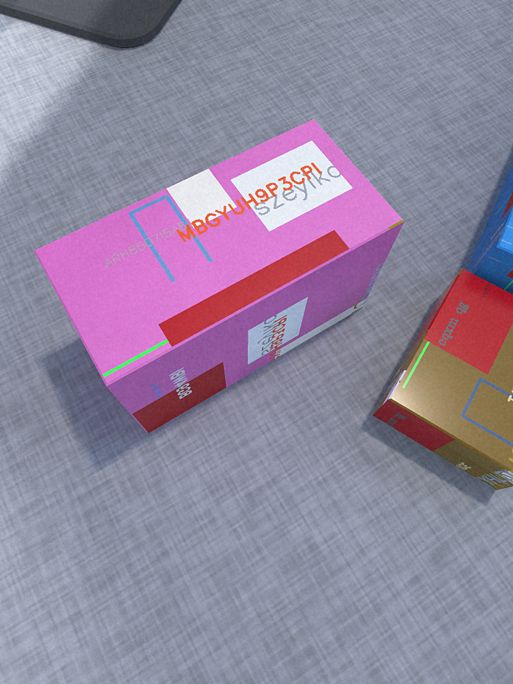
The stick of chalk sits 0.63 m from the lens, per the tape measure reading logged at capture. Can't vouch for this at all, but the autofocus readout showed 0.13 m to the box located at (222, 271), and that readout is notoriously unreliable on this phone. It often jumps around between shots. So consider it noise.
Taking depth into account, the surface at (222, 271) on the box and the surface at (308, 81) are 0.22 m apart.
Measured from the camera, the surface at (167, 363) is 0.19 m away.
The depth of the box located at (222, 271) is 0.19 m.
